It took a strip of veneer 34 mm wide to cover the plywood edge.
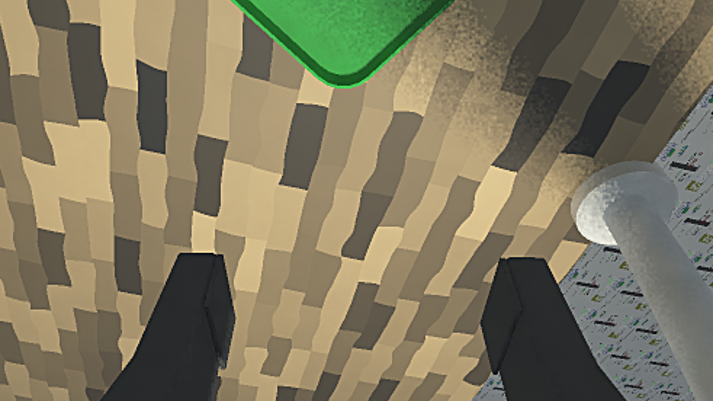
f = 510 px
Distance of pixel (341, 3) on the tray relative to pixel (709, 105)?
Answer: 1424 mm
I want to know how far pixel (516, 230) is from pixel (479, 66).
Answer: 190 mm
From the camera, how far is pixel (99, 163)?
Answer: 486 mm
